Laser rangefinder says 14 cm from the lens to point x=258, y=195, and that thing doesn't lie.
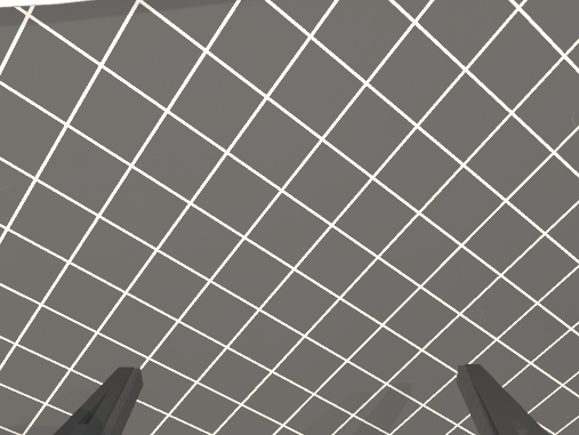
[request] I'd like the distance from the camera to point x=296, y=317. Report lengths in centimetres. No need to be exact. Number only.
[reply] 16
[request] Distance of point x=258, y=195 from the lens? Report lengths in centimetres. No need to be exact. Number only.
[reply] 14
